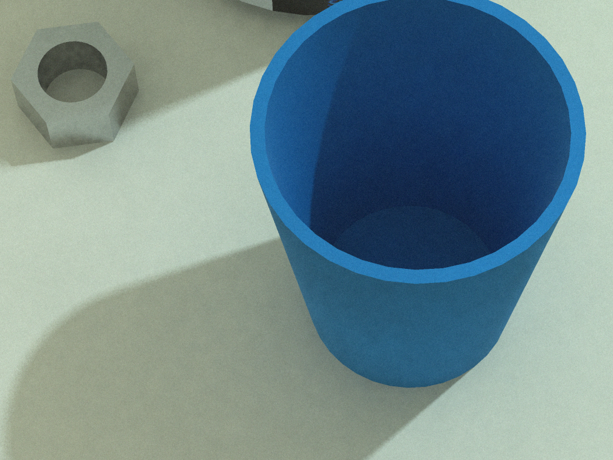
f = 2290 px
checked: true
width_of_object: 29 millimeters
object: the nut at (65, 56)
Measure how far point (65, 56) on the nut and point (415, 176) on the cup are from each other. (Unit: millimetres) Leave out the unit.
92

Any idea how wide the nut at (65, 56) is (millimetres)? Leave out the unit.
29

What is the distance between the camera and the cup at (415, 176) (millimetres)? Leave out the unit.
528

